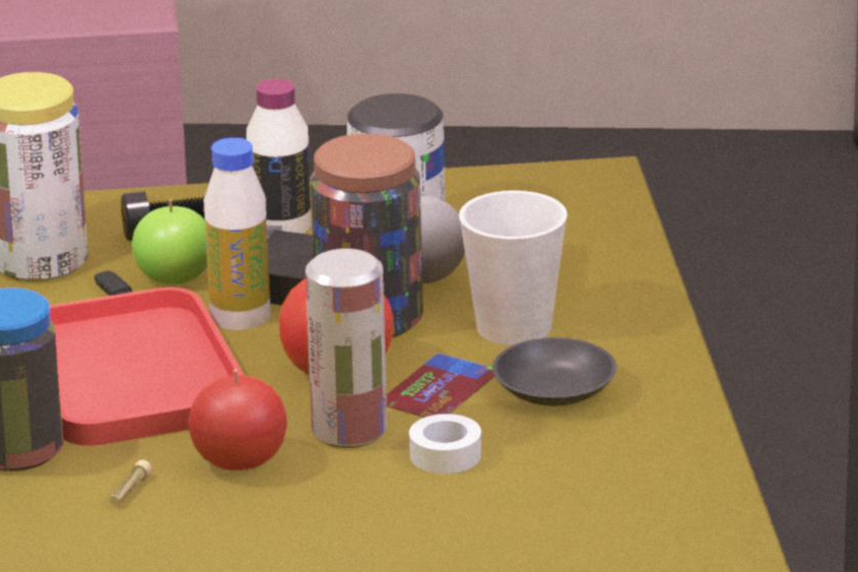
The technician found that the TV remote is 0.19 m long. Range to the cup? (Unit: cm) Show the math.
Physical span ≈ 6.6 cm
Endpoints: (468, 268), (558, 268)
Span in the image = 558 - 468 = 90 px
Focal length ≈ 3630 px
Distance from the camera = focal length × physical span / span in the image = 3630 × 6.6 / 90 = 266.2 cm
